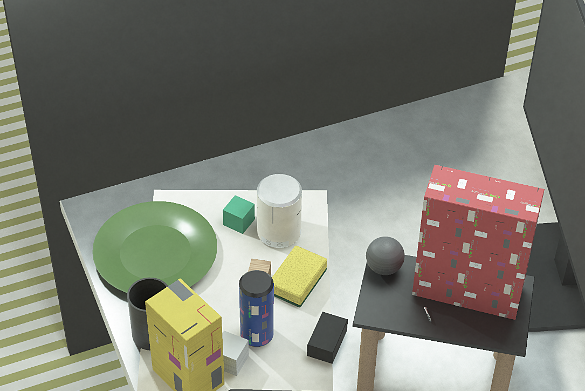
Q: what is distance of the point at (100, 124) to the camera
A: The camera is 2.5 m from the point at (100, 124).
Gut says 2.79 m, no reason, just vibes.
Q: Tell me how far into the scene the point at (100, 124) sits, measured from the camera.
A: About 2.5 m from the camera.
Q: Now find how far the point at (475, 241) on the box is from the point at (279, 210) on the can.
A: Somewhere around 0.45 m.
